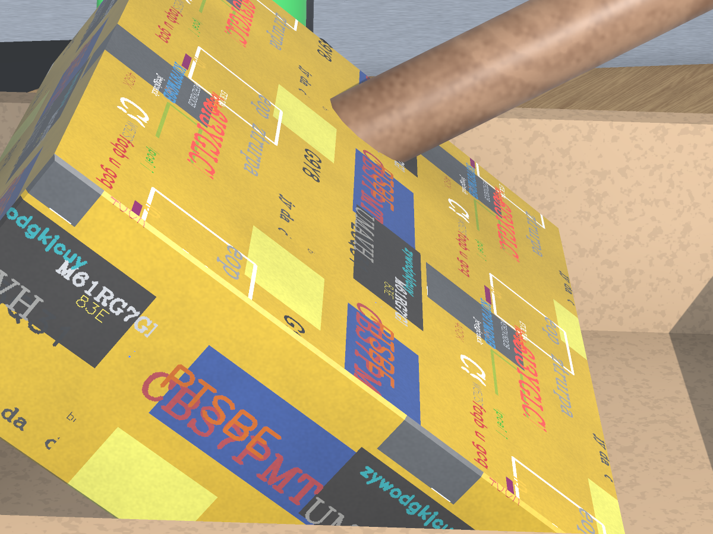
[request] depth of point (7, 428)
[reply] Roughly 37cm
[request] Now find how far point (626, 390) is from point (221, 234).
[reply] Roughly 22cm
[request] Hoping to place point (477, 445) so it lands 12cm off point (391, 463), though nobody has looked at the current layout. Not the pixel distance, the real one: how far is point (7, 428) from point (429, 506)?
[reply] Roughly 9cm
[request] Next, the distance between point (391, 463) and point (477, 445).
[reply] Roughly 2cm
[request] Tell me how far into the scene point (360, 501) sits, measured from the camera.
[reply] Roughly 37cm
